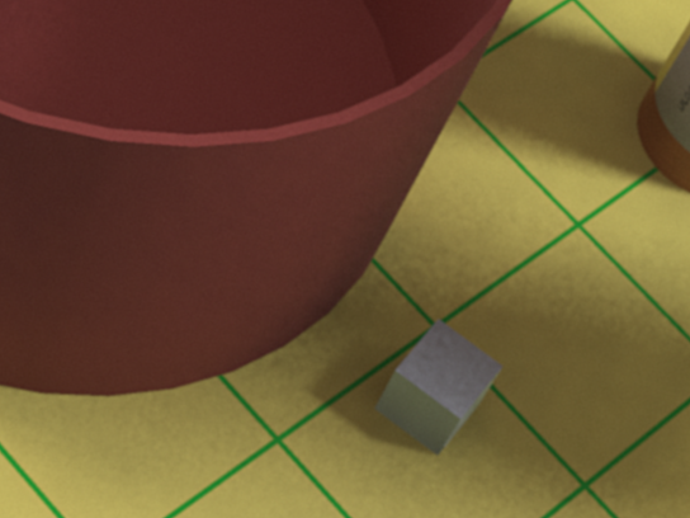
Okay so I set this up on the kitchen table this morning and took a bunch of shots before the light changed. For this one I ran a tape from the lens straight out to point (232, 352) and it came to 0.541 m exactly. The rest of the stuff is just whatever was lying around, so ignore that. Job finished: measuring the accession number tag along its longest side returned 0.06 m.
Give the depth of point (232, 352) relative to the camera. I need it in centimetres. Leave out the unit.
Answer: 54.1
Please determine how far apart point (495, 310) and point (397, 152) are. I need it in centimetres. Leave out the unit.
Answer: 10
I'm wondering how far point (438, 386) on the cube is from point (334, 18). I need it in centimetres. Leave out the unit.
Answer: 13.1
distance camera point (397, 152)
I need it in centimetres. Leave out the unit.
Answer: 49.6
